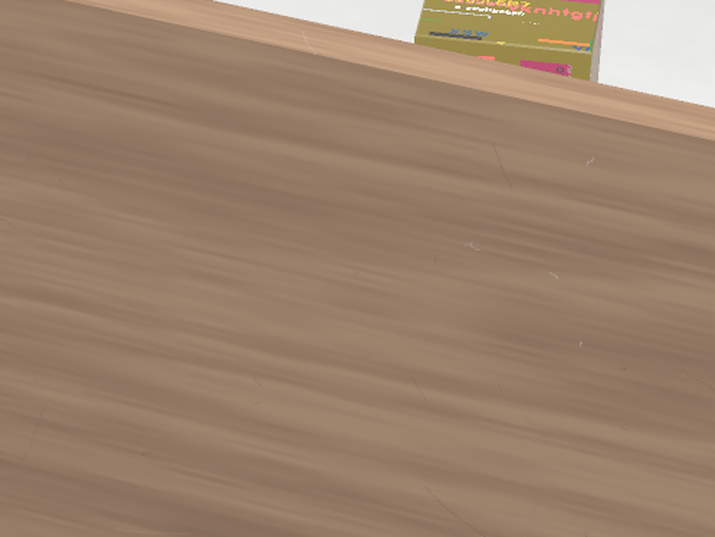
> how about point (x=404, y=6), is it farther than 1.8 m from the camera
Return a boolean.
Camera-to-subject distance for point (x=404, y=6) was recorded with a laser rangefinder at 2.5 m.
True.
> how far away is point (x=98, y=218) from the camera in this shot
Depth: 1.5 m.
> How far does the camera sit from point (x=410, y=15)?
That's 2.5 m.
